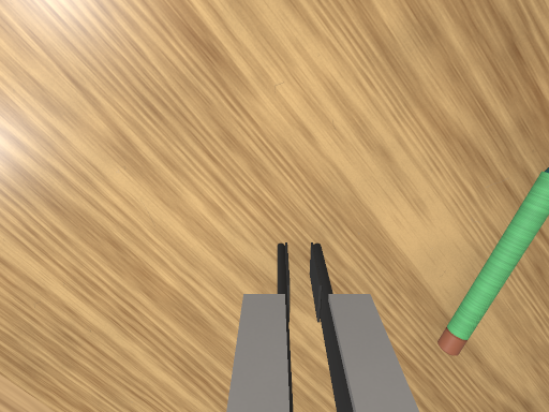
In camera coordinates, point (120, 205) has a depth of 15.7 centimeters.
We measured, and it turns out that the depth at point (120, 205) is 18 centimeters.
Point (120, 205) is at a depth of 18 centimeters.
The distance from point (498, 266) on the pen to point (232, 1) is 18.7 centimeters.
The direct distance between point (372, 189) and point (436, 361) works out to 12.5 centimeters.
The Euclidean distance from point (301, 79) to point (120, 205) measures 11.2 centimeters.
